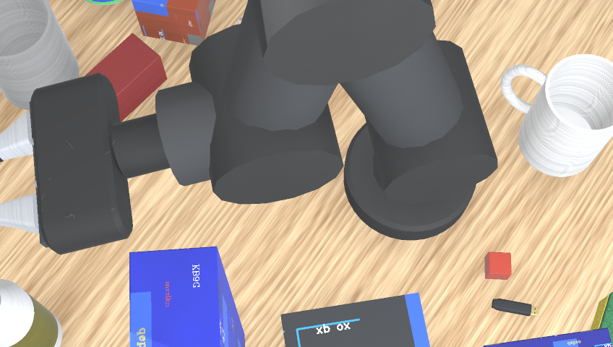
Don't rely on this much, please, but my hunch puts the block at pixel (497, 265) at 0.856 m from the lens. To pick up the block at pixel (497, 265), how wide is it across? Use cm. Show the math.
Depth ≈ 80.3 cm
Edges: (484, 265), (510, 265)
Span in the image = 510 − 484 = 26 px
Focal length ≈ 890 px
Real span = depth × span in the image / focal length = 80.3 × 26 / 890 = 2.3 cm
